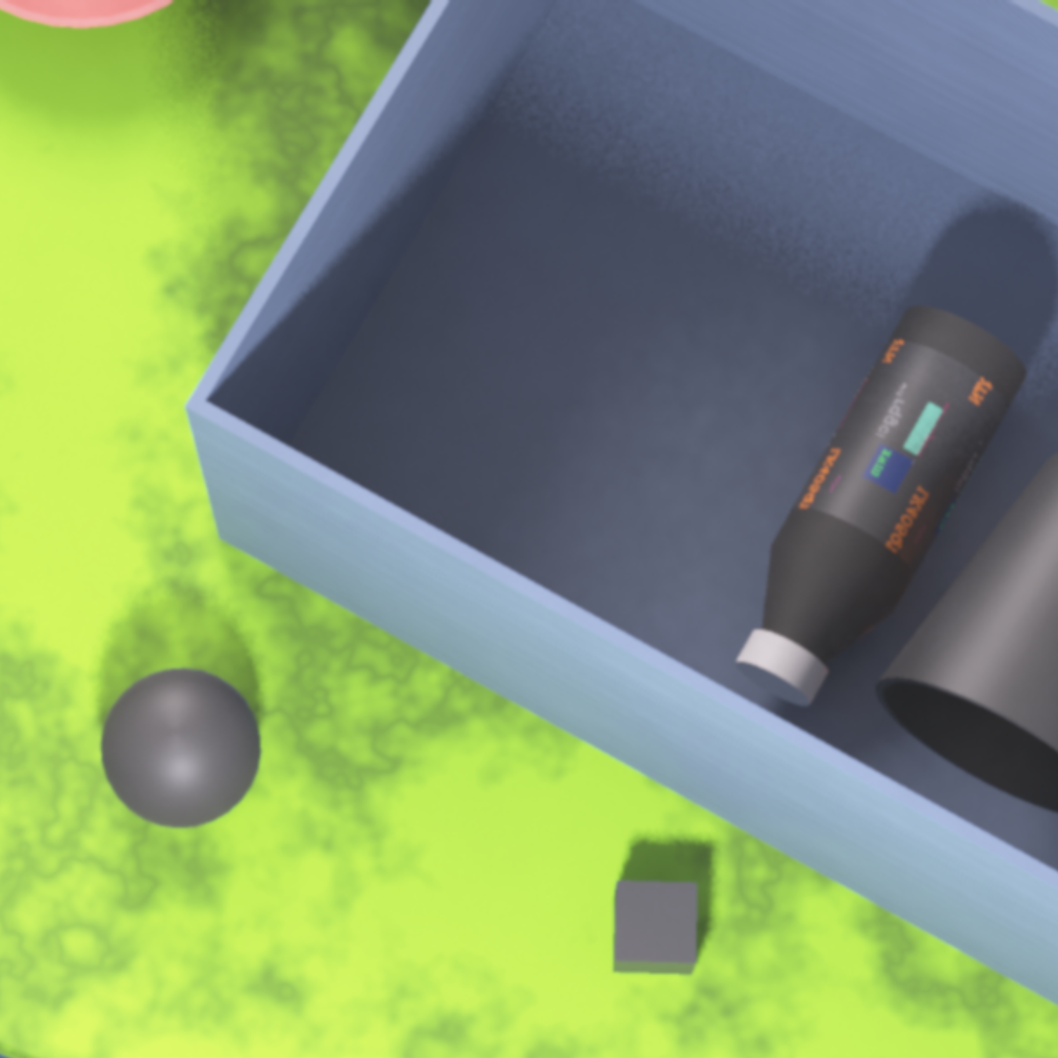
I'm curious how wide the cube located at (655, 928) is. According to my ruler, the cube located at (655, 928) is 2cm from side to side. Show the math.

Physical size = 2.0 cm (from the question)
No estimate is needed, so the answer is 2.0 cm.
